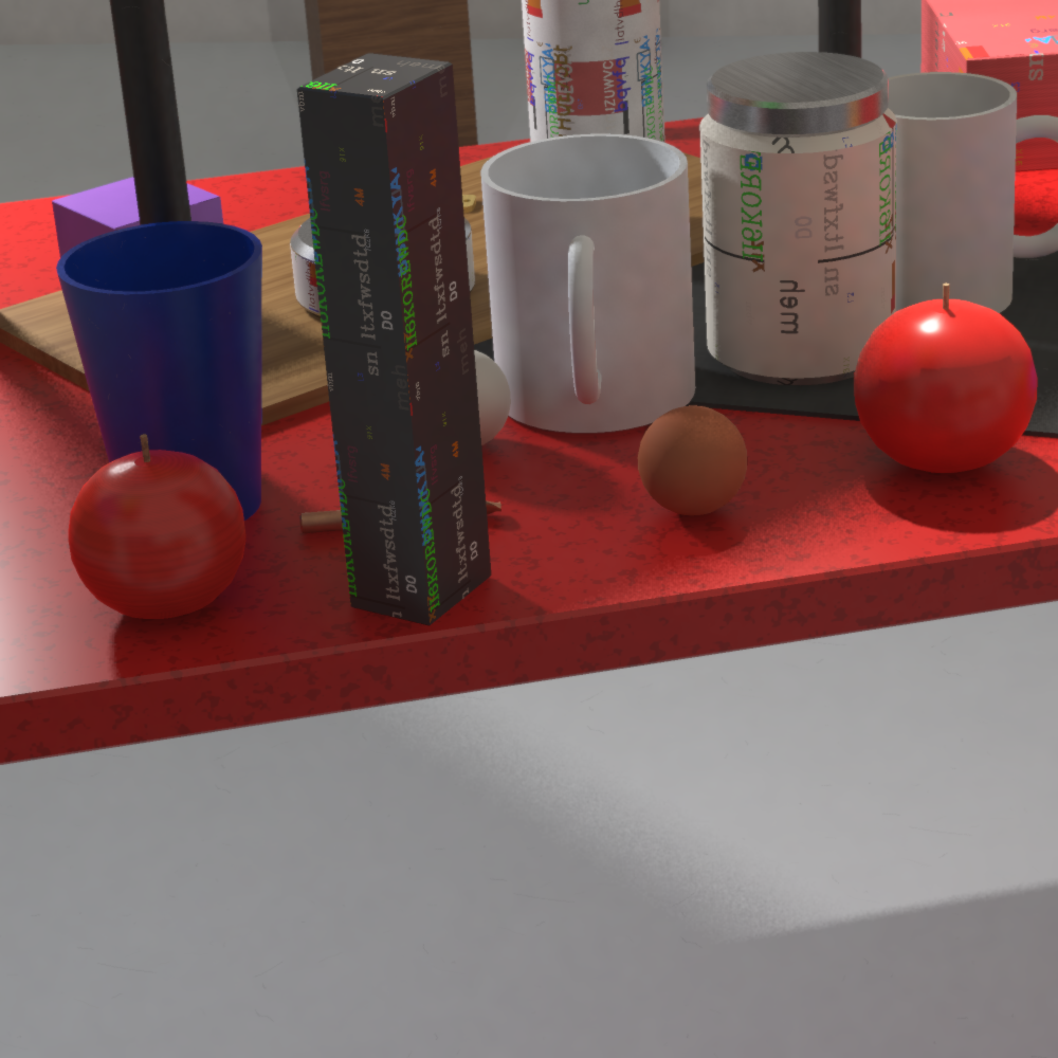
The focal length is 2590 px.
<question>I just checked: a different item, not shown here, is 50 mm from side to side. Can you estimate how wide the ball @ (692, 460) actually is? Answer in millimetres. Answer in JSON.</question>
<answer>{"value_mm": 42}</answer>
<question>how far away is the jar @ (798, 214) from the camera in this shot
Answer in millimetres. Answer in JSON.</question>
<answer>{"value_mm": 1077}</answer>
